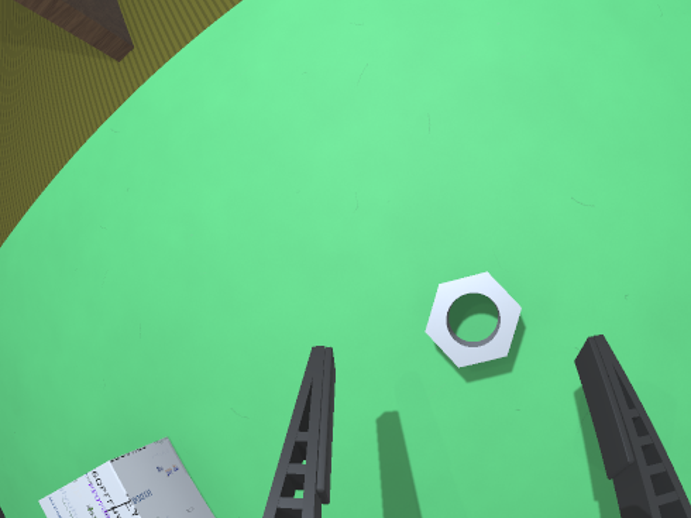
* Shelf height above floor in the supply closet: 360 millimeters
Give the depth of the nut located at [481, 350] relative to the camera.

153 millimeters or so.

